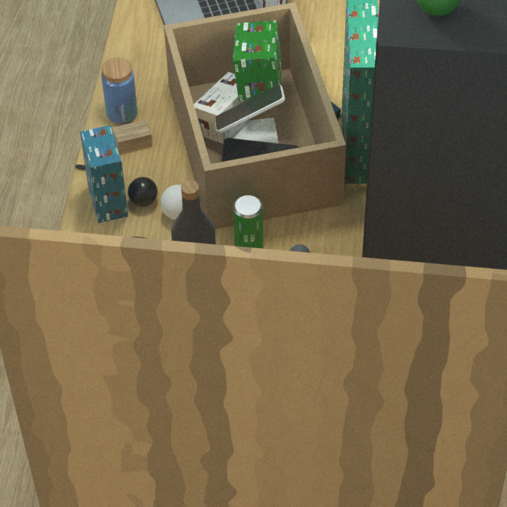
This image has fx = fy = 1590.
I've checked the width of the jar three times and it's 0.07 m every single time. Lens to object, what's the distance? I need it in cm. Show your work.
True size = 7.0 cm (your figure)
Opposite edges: (103, 92), (134, 88)
Size in pixels = sqrt((134 - 103)^2 + (92 - 88)^2) = 31 px
Distance from the camera = focal length * true size / size in pixels = 1590 * 7.0 / 31 = 359.0 cm
